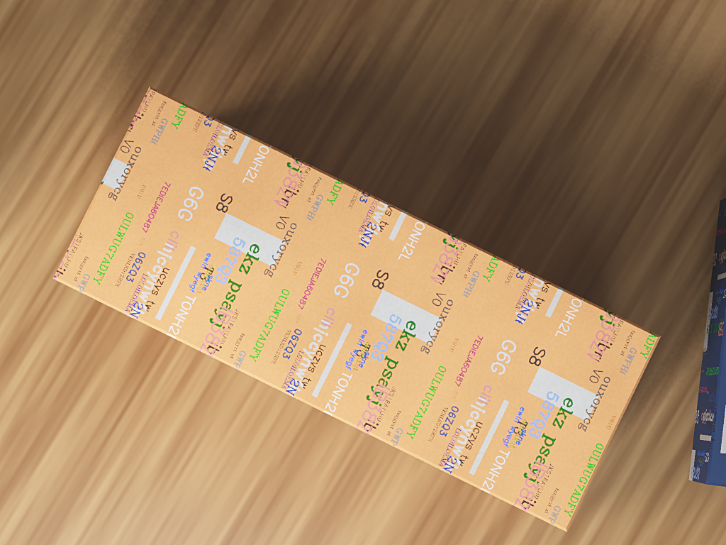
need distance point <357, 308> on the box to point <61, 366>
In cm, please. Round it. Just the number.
14
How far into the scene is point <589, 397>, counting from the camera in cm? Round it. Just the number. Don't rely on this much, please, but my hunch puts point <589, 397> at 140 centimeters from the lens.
57
